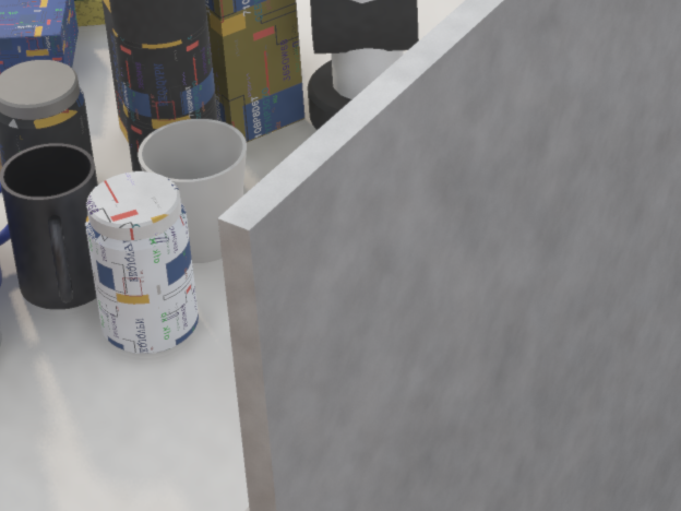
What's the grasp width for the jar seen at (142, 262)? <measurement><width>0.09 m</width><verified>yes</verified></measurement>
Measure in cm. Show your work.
Real size = 9.0 cm (given)
So the width is 9.0 cm.
